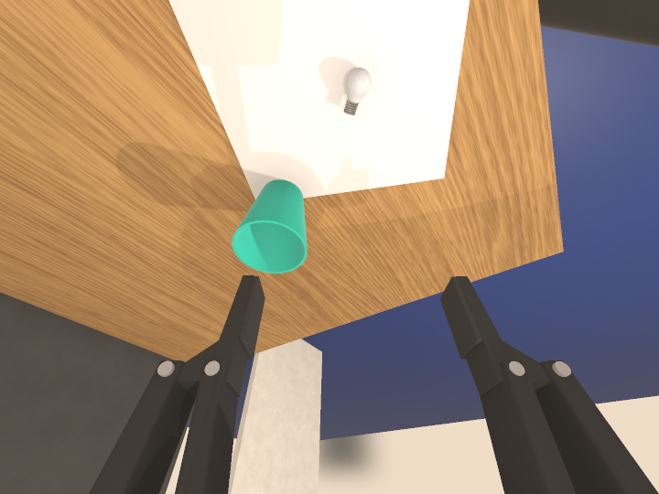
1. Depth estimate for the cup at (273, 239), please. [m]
approximately 0.379 m
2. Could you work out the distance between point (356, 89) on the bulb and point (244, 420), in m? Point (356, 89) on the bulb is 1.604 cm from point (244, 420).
I think there's been a mix-up: it looks like 1.604 m, not 1.604 cm.
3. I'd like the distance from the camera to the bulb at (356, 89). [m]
approximately 0.27 m
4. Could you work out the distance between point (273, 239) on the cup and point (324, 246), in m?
approximately 0.112 m
